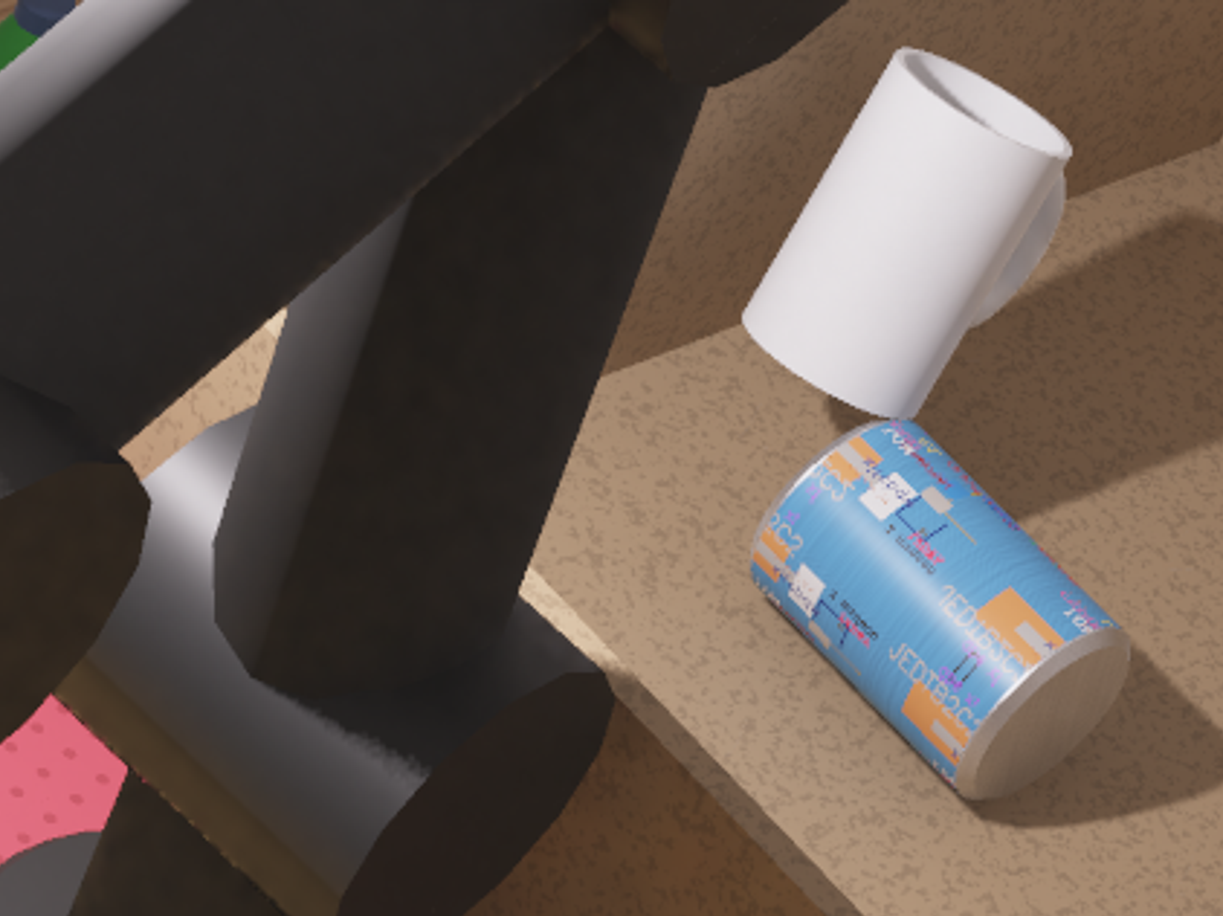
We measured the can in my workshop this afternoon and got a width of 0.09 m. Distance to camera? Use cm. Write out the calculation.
True size ≈ 9.0 cm, as given
Endpoints: (857, 689), (1019, 527)
Size in the image = √((1019 − 857)² + (689 − 527)²) = 229 px
Focal length ≈ 6630 px
Distance from the camera = focal length × true size ÷ size in the image = 6630 × 9.0 ÷ 229 = 260.6 cm
